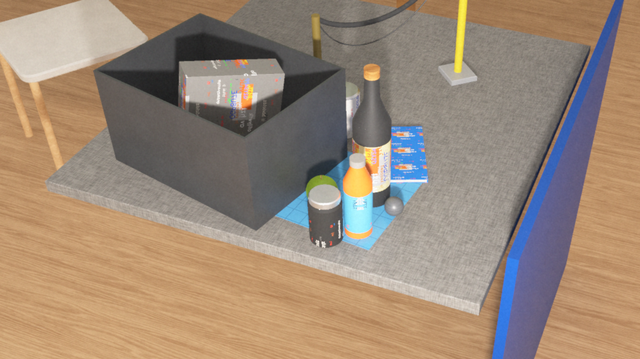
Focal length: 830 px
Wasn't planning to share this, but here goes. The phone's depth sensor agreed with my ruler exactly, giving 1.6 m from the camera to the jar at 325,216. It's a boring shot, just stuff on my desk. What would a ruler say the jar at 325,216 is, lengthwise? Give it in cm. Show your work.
Distance from the camera = 160.0 cm (from the question)
Endpoints: (324, 184), (326, 247)
Apparent size = sqrt((326 - 324)**2 + (247 - 184)**2) = 63 px
True size = distance from the camera * apparent size / focal length = 160.0 * 63 / 830 = 12.1 cm
